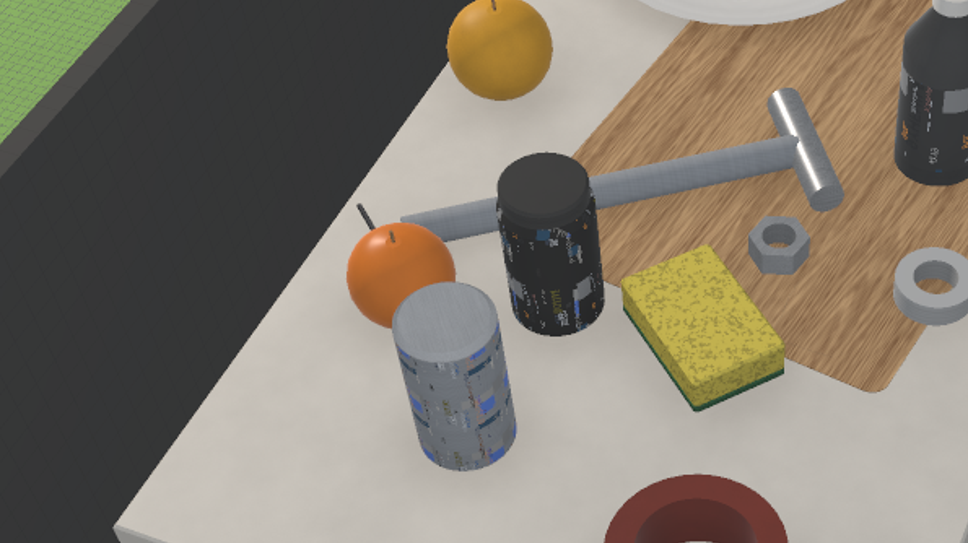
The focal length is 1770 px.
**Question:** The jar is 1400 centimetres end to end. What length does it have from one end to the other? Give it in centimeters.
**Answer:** 1400 centimetres can't be right. It looks like about 13 centimetres.

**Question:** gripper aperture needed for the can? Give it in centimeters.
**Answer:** 6.3 centimetres

